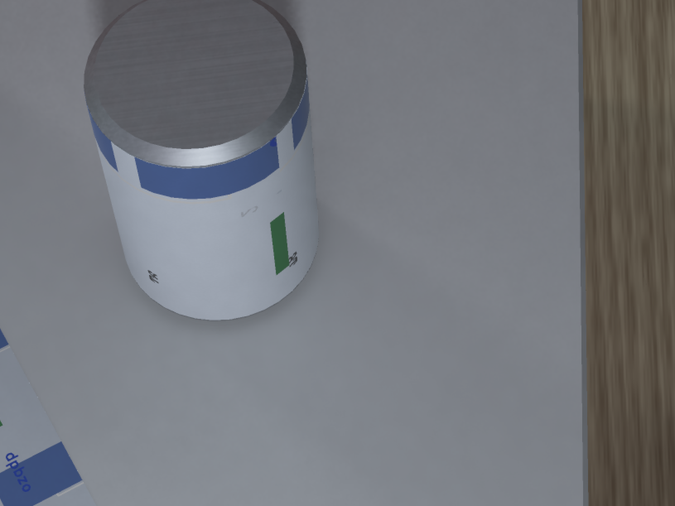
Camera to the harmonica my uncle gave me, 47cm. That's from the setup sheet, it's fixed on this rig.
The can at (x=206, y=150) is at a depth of 58cm.
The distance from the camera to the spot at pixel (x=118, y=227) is 65cm.
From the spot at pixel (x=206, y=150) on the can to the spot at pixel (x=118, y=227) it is 9cm.
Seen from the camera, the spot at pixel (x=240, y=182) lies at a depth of 59cm.
